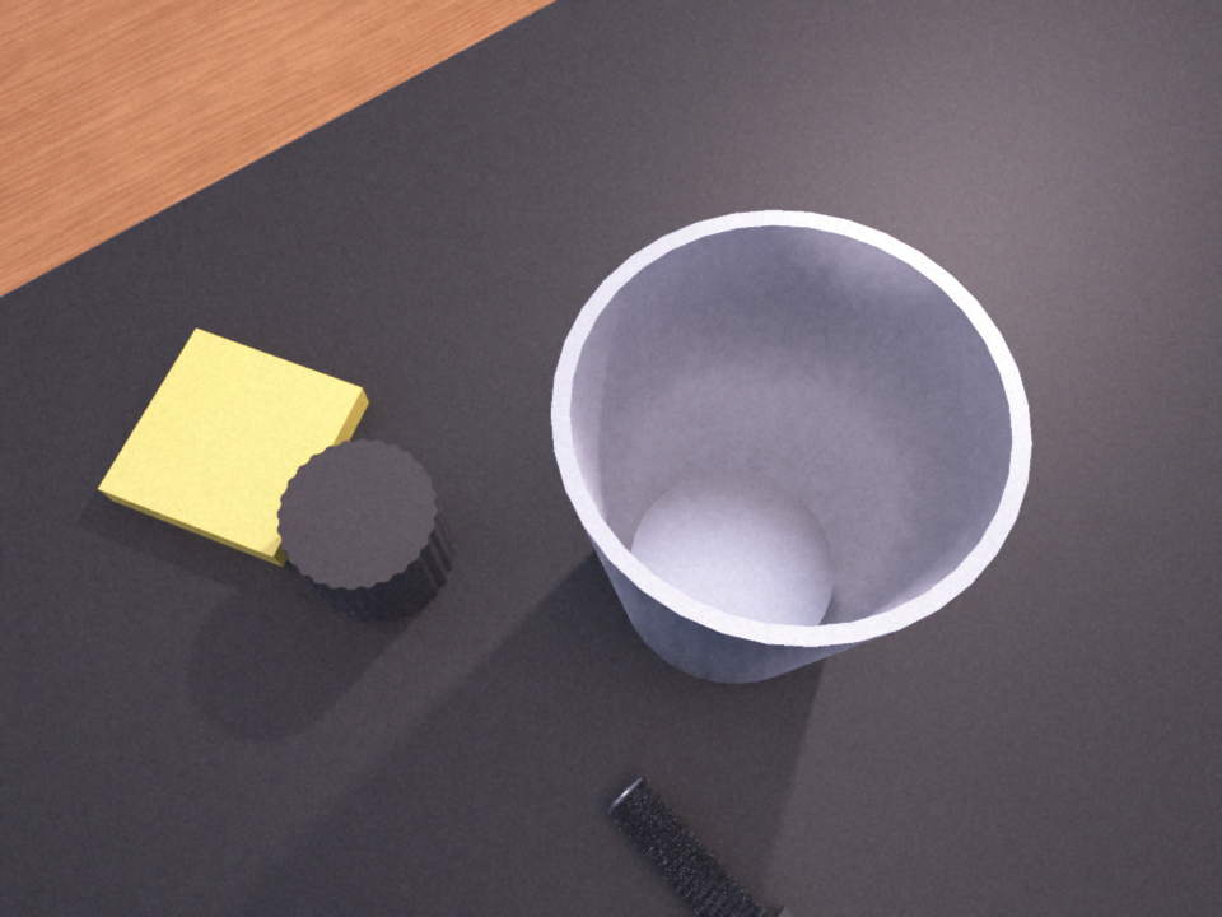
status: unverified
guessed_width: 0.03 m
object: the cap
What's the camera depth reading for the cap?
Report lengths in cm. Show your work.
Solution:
Real size ≈ 4.3 cm
Endpoints: (308, 462), (433, 597)
Size in pixels = √((433 − 308)² + (597 − 462)²) = 184 px
Focal length ≈ 1060 px
Depth = focal length × real size ÷ size in pixels = 1060 × 4.3 ÷ 184 = 24.8 cm
